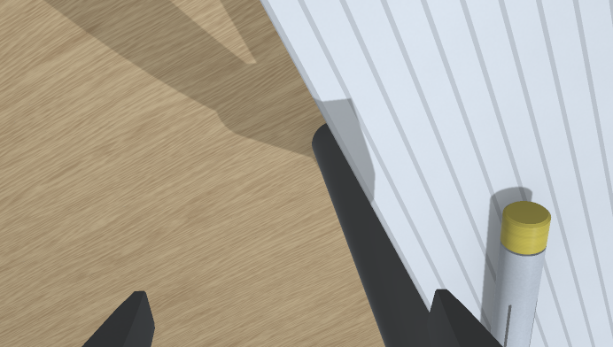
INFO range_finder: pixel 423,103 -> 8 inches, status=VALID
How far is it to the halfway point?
4 inches
